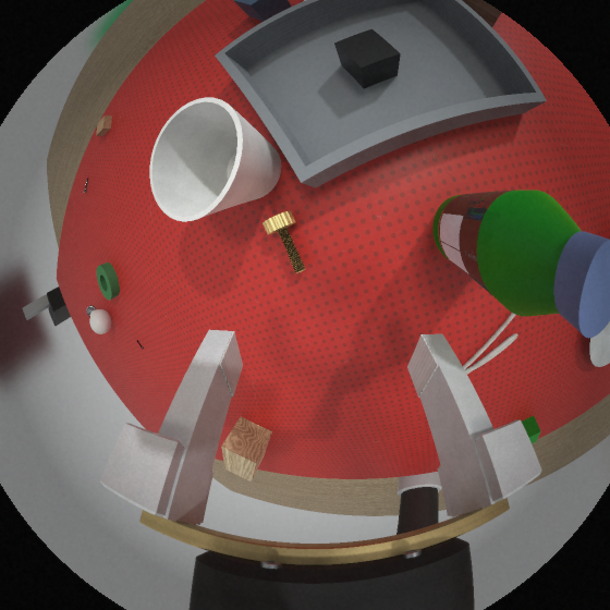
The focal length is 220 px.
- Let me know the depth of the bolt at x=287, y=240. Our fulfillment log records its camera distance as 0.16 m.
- 0.16 m
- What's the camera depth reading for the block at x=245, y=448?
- 0.27 m
